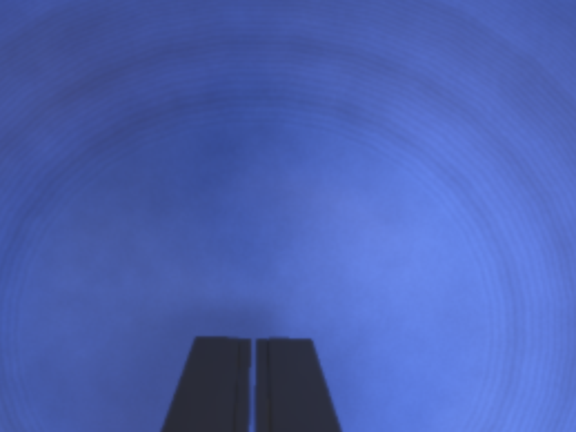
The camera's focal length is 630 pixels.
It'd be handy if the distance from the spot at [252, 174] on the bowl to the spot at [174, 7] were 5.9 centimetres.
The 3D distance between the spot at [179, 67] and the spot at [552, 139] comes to 6.4 centimetres.
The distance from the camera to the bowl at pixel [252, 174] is 11.8 centimetres.
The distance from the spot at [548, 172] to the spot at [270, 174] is 4.9 centimetres.
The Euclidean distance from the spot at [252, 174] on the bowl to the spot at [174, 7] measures 3.4 centimetres.
